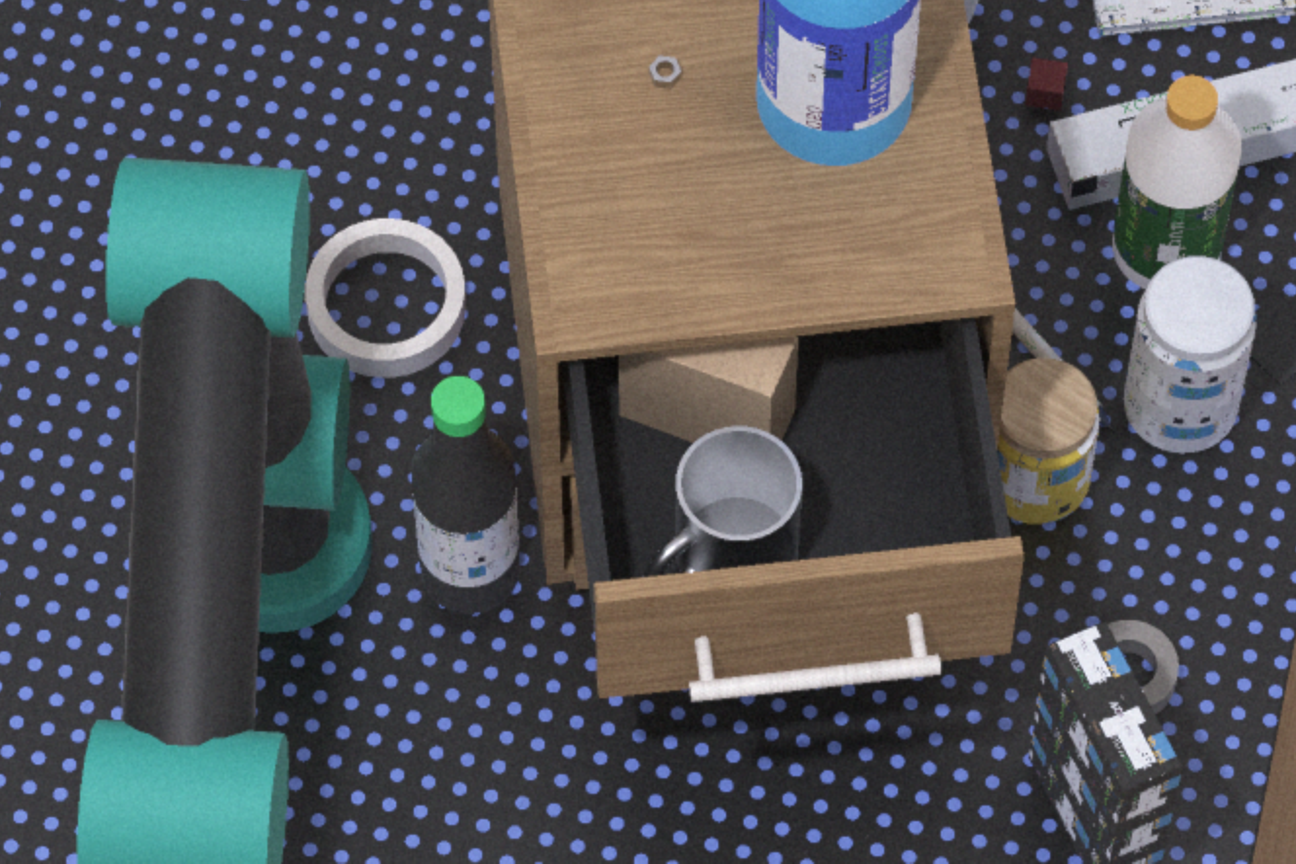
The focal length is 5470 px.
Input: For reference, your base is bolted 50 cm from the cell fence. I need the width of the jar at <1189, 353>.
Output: The width of the jar at <1189, 353> is 7 cm.
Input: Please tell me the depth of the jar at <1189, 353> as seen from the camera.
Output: Measured from the camera, the jar at <1189, 353> is 320 cm away.
